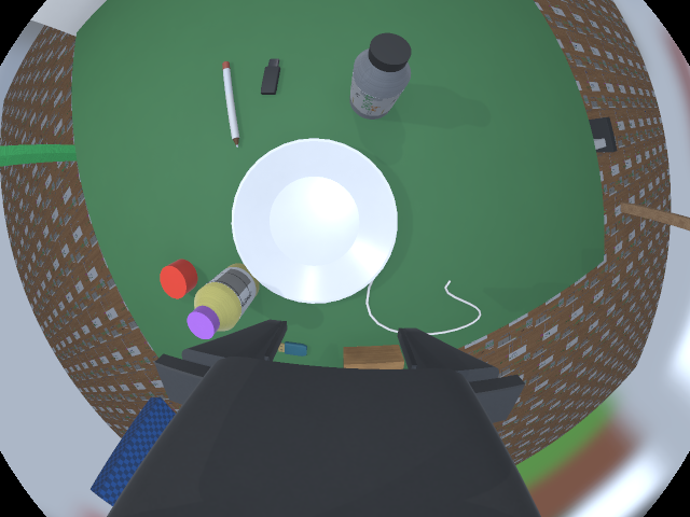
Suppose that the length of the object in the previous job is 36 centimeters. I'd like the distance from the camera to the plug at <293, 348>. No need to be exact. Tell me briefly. Roughly 32 centimeters.
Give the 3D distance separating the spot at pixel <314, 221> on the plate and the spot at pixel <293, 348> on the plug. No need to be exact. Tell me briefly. About 18 centimeters apart.
